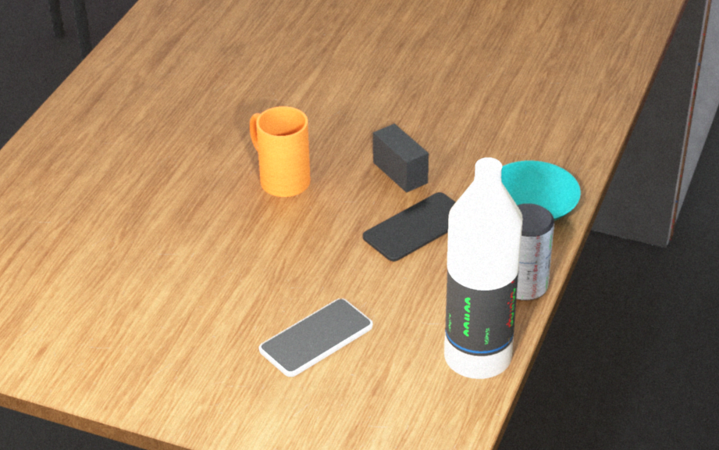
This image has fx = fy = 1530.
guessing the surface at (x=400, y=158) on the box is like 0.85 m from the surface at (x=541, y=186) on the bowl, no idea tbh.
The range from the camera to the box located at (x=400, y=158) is 2.21 m.
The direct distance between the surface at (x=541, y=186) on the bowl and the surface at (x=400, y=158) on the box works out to 0.21 m.
